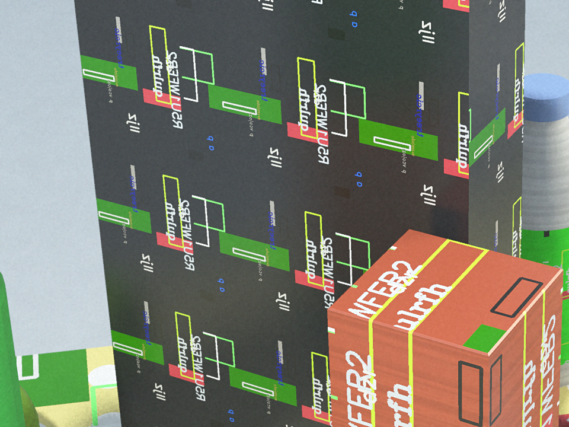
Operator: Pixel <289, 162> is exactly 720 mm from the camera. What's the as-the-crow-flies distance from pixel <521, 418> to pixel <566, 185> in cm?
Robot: 19.8
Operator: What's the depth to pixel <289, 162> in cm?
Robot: 72
